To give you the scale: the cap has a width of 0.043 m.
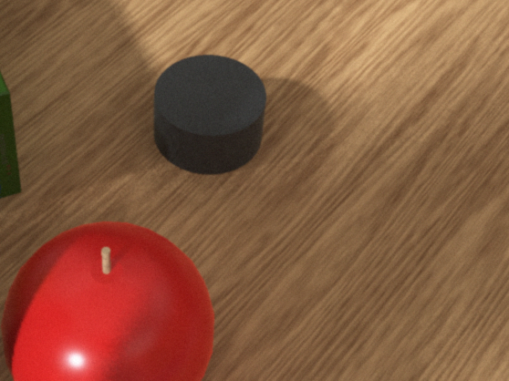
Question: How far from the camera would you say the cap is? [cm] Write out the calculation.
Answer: Real size = 4.3 cm, as given
Endpoints: (154, 113), (264, 116)
Size in the image = √((264 − 154)² + (116 − 113)²) = 110 px
Focal length ≈ 1190 px
Depth = focal length × real size / size in the image = 1190 × 4.3 / 110 = 46.5 cm
